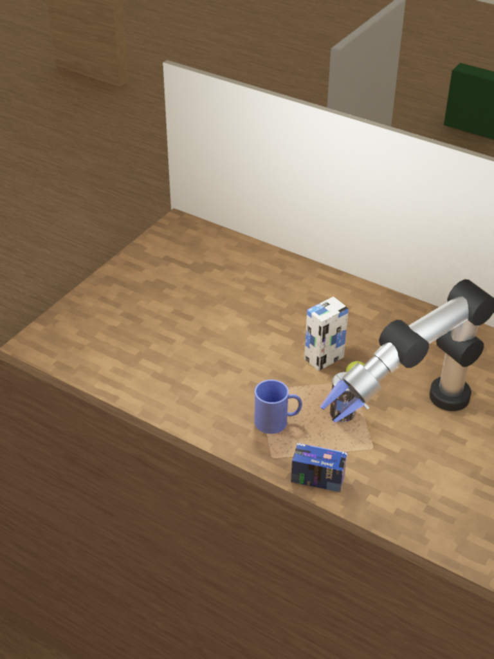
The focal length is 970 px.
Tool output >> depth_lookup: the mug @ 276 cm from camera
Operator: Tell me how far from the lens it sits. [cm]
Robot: 276 cm
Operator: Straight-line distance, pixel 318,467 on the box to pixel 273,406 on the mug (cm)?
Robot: 24 cm
